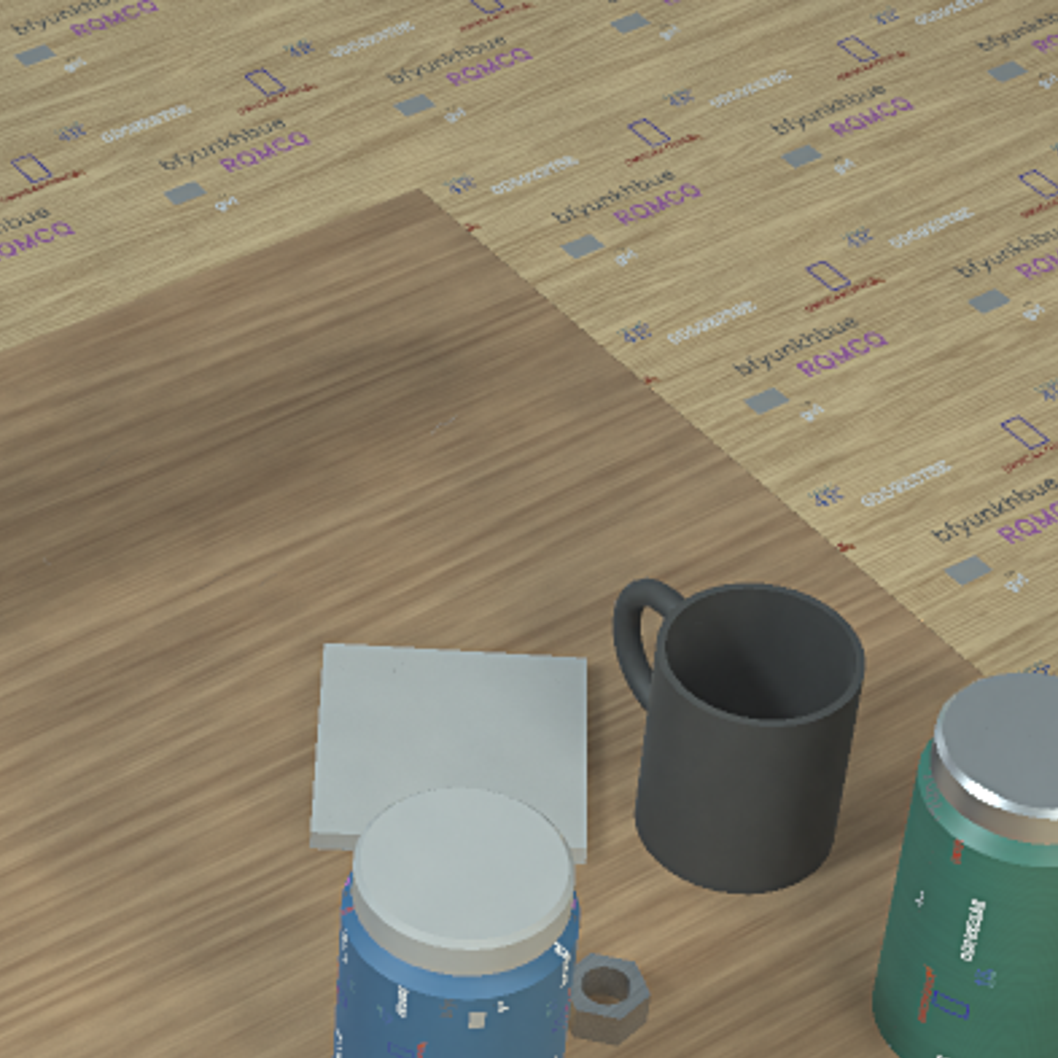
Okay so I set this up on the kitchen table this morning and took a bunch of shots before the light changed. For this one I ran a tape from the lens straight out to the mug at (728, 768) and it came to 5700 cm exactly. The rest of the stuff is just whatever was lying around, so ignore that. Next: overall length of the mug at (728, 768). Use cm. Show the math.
5700 cm can't be right, so I'll go by the picture.
Depth ≈ 126.4 cm
Opposite edges: (732, 892), (741, 583)
Apparent span = √((741 − 732)² + (892 − 583)²) = 309 px
Focal length ≈ 3750 px
Physical span = depth × apparent span ÷ focal length = 126.4 × 309 ÷ 3750 = 10.4 cm
